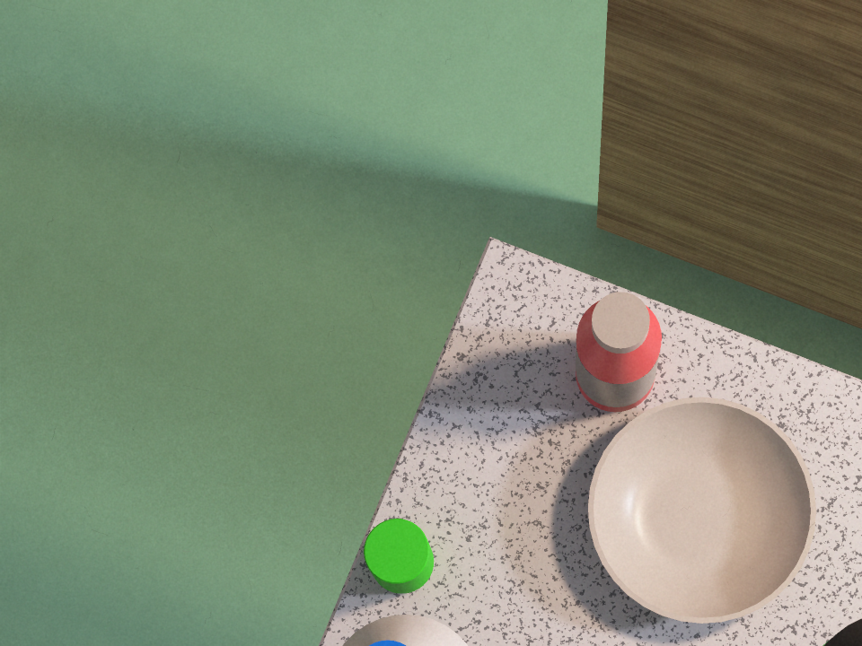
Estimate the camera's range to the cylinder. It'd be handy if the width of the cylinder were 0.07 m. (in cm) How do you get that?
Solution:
Real span ≈ 3.4 cm
Edges: (370, 570), (427, 542)
Apparent span = √((427 − 370)² + (570 − 542)²) = 64 px
Focal length ≈ 2410 px
Distance = focal length × real span ÷ apparent span = 2410 × 3.4 ÷ 64 = 128.0 cm
